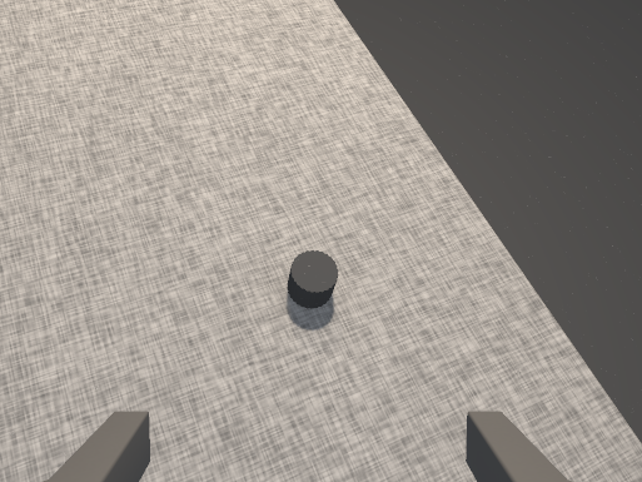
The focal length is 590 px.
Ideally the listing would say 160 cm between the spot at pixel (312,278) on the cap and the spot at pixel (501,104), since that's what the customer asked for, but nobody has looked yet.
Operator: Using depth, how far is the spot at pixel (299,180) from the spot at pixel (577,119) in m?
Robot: 1.624 meters or so.
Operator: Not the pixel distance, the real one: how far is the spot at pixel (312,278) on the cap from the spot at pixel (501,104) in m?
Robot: About 1.595 meters apart.
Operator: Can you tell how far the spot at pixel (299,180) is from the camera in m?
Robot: I'd estimate 0.437 meters.
